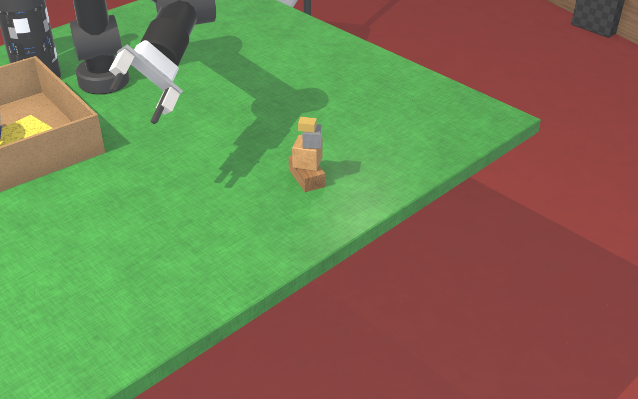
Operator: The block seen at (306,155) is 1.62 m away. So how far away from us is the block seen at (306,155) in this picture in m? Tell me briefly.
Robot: The depth at the block seen at (306,155) is 1.62 m.
